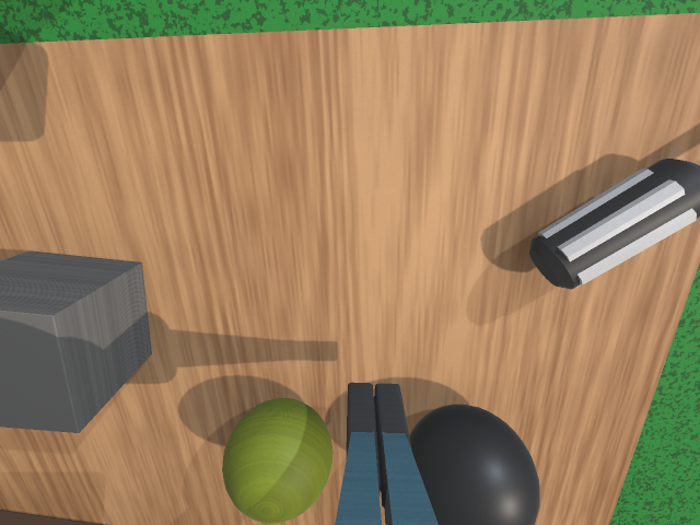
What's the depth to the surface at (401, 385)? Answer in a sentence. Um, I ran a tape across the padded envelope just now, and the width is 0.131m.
Along the camera's viewing axis, the surface at (401, 385) is 0.149m out.

